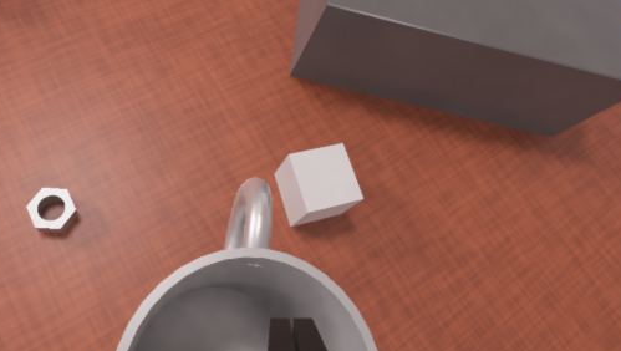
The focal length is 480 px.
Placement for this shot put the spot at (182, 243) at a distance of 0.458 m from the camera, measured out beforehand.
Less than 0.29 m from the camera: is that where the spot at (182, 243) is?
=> No
